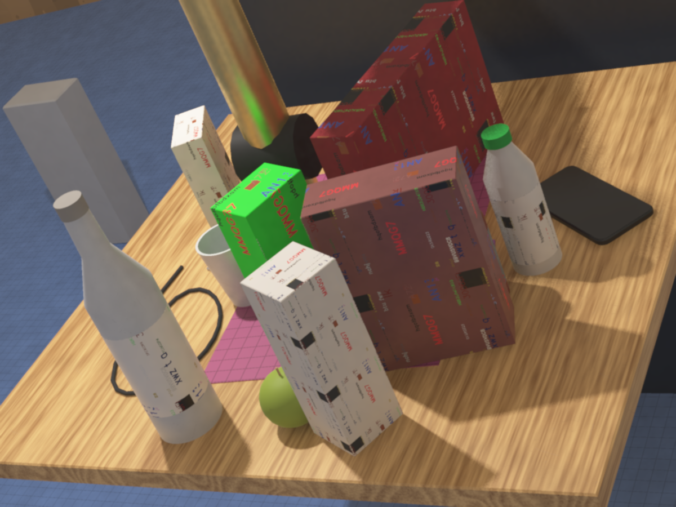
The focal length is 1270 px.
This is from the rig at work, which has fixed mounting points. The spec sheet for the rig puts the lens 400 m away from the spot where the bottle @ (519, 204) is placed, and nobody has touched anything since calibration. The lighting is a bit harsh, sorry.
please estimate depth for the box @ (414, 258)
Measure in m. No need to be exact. About 1.3 m
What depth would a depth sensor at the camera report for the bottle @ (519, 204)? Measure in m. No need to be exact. Roughly 1.3 m. The 400 m figure must have the wrong number or unit.
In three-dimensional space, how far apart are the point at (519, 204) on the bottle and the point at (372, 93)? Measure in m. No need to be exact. About 0.2 m
